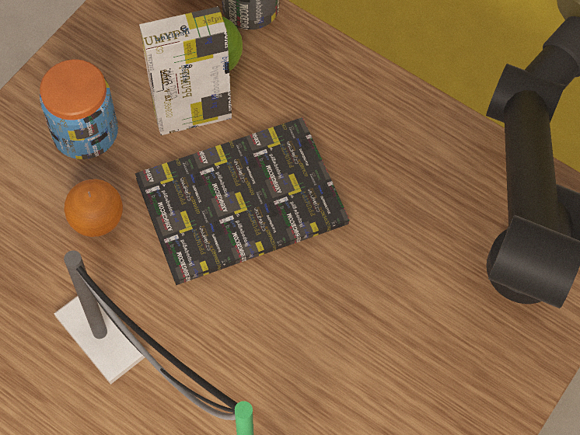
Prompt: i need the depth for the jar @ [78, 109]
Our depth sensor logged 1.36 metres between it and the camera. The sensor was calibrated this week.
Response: 1.36 metres

